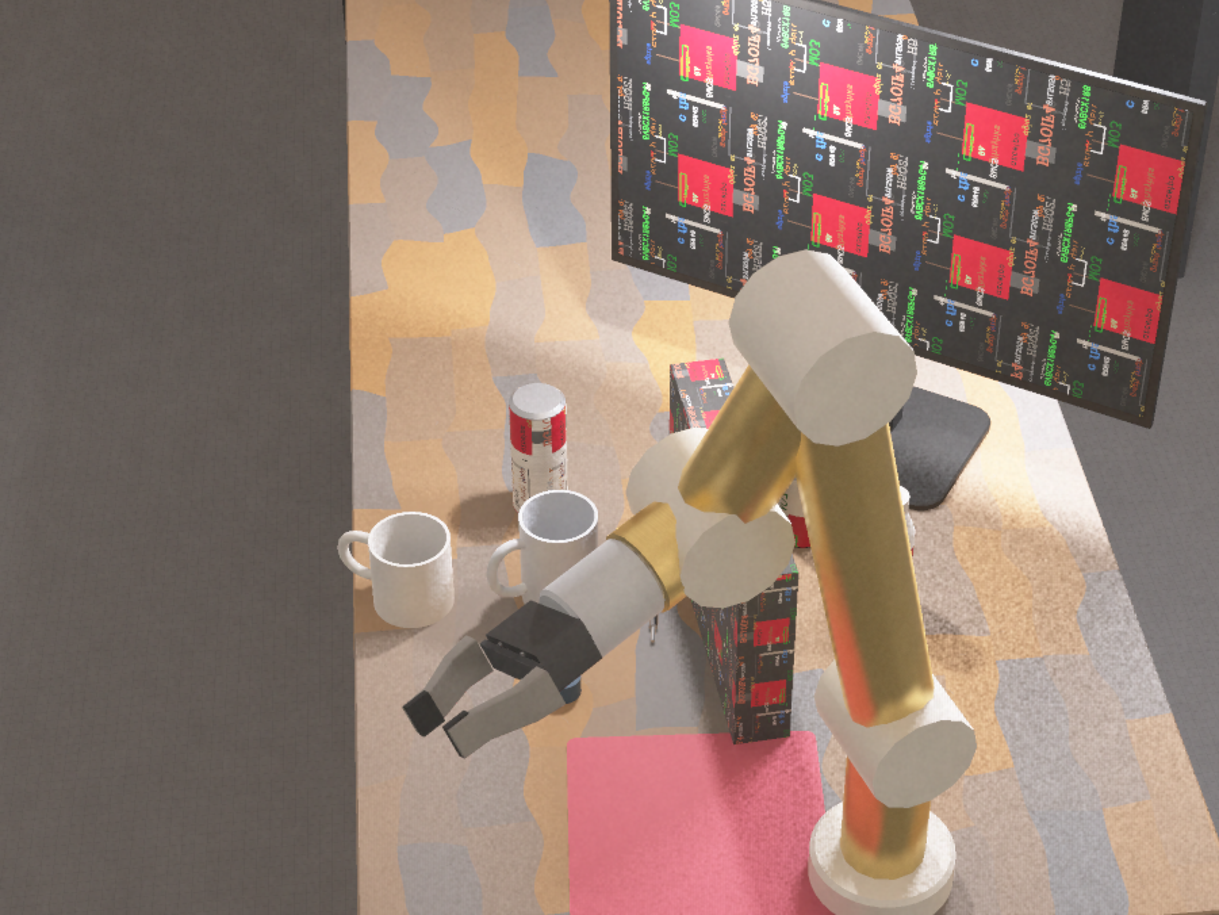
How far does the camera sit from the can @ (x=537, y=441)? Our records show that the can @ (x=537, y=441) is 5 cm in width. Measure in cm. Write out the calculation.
True span = 5.0 cm (your figure)
Opposite edges: (512, 449), (566, 446)
Span in pixels = √((566 − 512)² + (449 − 446)²) = 54 px
Focal length ≈ 2450 px
Depth = focal length × true span / span in pixels = 2450 × 5.0 / 54 = 226.9 cm
